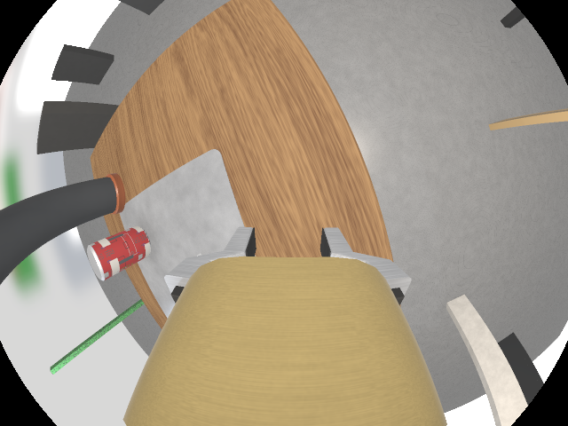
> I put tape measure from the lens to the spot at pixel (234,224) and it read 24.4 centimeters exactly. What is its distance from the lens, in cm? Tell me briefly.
Depth: 24.4 centimeters.
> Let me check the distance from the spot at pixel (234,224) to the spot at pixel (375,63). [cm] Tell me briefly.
108 centimeters
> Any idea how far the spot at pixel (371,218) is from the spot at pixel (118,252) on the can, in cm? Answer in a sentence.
I get 37.9 centimeters.
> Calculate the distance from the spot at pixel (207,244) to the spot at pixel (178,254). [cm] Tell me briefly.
7.5 centimeters
